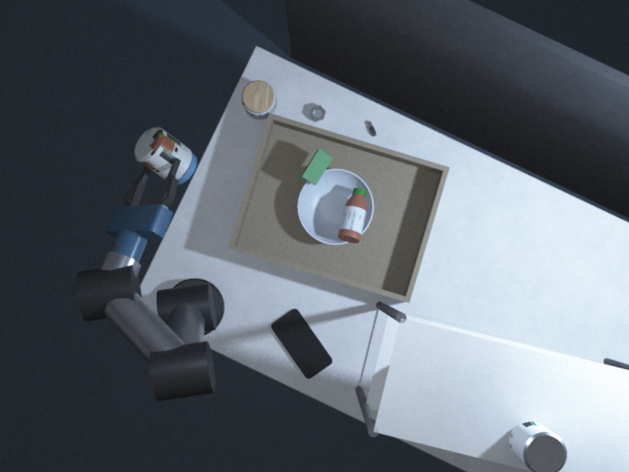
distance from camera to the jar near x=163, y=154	2.04 meters
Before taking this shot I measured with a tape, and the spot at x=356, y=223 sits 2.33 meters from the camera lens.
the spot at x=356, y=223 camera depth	2.33 meters
